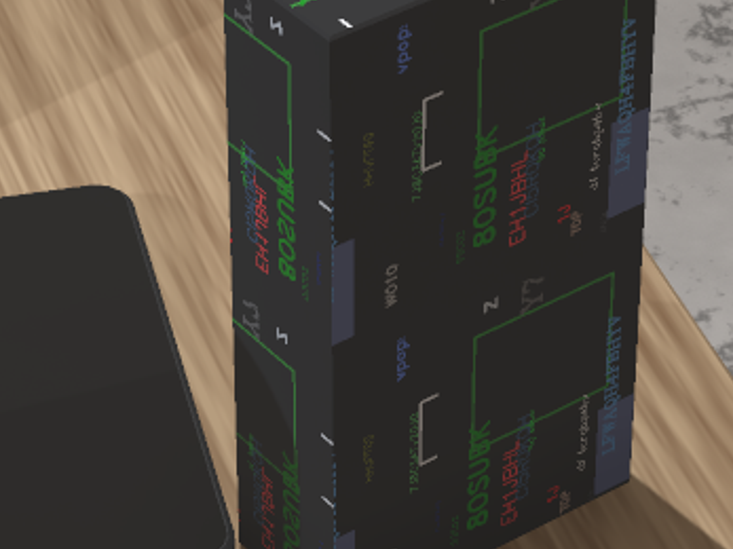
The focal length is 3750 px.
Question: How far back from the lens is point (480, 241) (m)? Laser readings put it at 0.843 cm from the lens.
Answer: It looks closer to 0.843 m, so I'd double-check that 0.843 cm.

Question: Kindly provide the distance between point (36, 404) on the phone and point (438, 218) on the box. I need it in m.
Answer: around 0.151 m

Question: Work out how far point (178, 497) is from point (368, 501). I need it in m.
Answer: around 0.063 m

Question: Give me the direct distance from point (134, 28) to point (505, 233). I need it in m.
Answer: around 0.267 m

